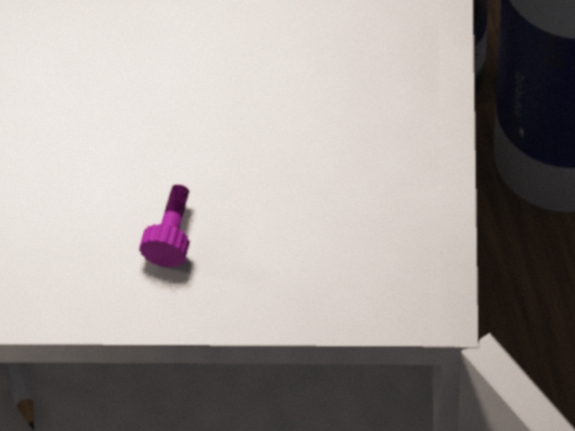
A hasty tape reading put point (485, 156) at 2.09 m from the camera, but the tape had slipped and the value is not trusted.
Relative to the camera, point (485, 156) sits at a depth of 1.92 m.
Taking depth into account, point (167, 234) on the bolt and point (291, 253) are 0.05 m apart.
